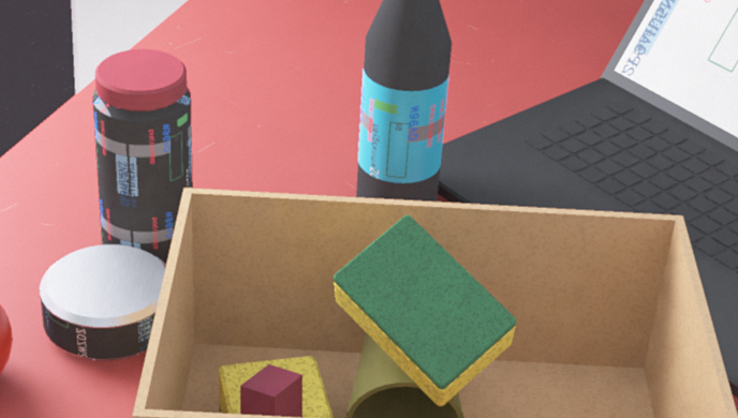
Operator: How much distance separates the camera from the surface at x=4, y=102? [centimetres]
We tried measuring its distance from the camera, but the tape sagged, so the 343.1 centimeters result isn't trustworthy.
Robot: ~298.5 centimeters.
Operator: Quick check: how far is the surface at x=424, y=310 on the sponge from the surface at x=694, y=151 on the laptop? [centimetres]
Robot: ~42.9 centimeters.
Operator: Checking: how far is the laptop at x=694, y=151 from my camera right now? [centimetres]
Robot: ~113.9 centimeters.
